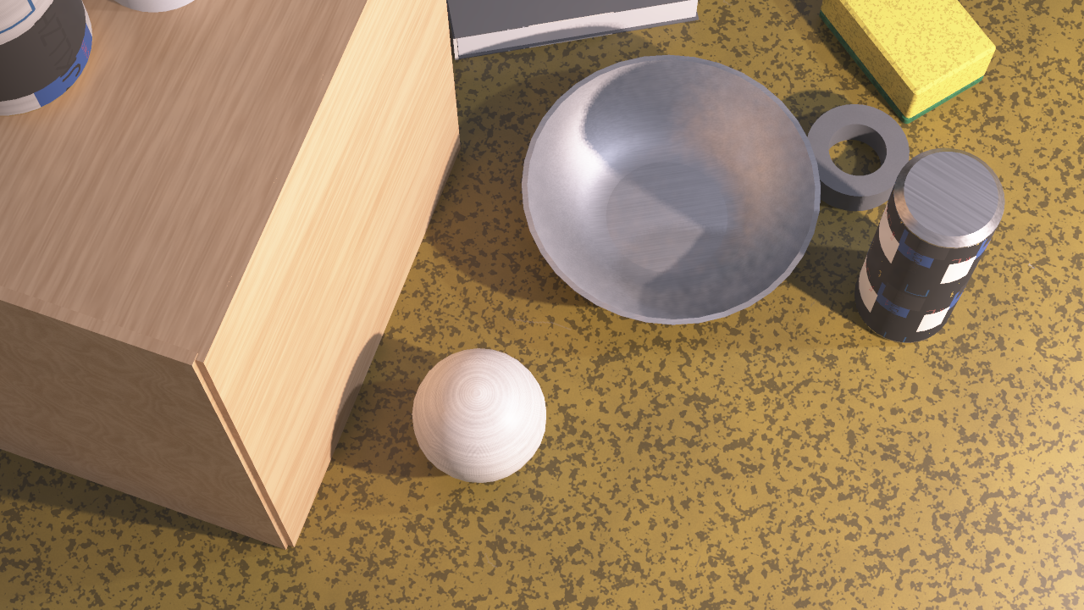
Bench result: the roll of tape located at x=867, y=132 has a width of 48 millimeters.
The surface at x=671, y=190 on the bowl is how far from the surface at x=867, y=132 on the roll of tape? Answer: Approximately 106 millimeters.
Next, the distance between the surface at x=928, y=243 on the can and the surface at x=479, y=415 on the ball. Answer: Approximately 215 millimeters.
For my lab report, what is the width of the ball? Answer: Approximately 62 millimeters.
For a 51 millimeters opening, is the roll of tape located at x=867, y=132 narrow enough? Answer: Yes.
